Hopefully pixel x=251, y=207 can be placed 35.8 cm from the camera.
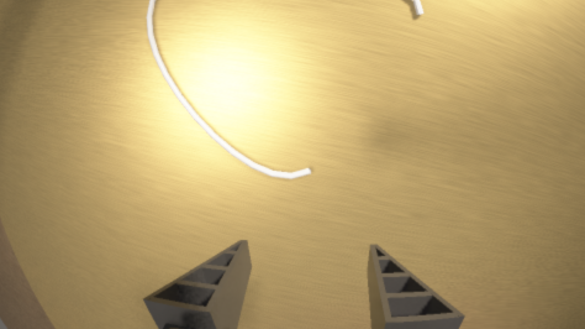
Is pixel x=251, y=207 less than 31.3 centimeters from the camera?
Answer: yes
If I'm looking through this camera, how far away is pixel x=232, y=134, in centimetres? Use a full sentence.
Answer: Pixel x=232, y=134 sits 24.6 centimeters from the camera.
